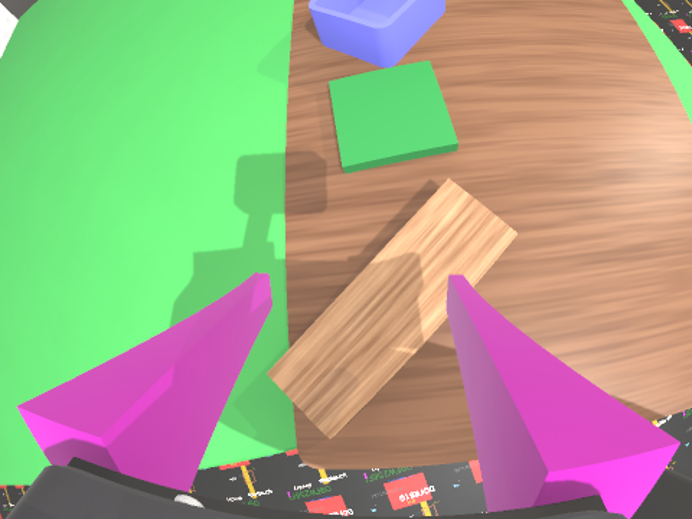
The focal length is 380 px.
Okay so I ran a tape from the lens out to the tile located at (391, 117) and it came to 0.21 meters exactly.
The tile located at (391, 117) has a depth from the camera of 0.21 meters.
